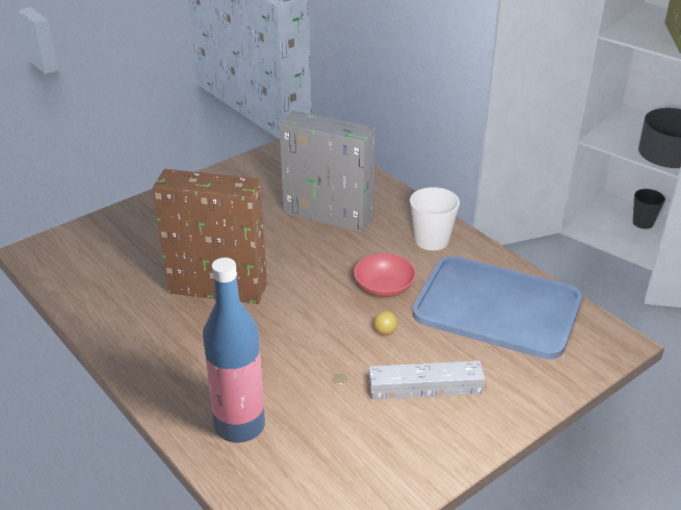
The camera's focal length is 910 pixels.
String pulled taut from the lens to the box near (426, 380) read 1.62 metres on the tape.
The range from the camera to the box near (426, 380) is 1.62 metres.
